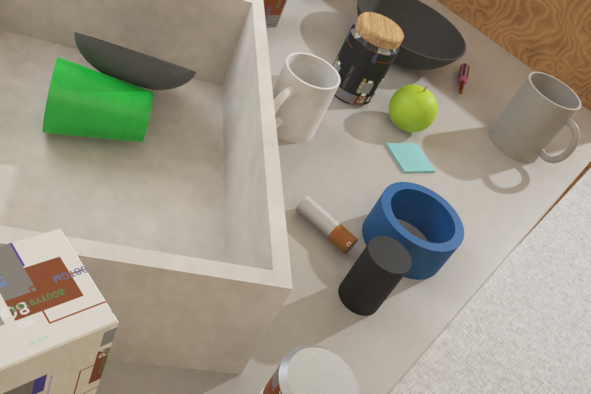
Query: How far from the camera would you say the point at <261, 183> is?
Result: Maybe 528mm.
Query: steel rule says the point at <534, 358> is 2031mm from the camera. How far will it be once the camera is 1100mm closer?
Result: That would be 931mm.
